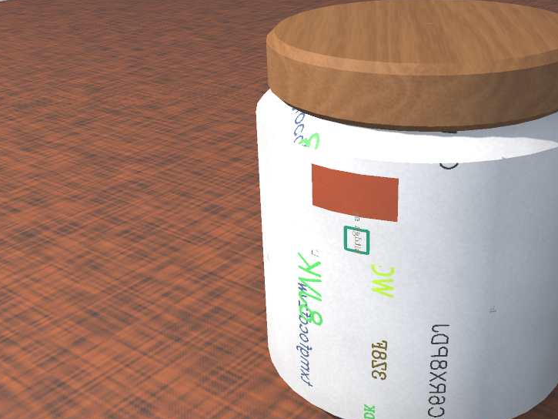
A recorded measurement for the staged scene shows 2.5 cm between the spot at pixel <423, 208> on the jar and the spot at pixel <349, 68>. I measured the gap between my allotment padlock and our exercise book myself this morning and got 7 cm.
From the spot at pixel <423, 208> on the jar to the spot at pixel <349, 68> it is 2.5 cm.
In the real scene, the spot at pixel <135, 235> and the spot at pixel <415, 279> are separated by 12.1 cm, point to point.
